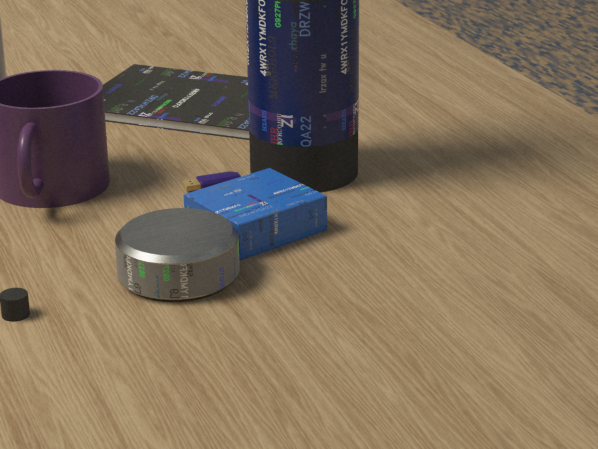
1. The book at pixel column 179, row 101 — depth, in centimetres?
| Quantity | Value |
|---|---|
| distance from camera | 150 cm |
The range from the camera to the book at pixel column 179, row 101 is 150 centimetres.
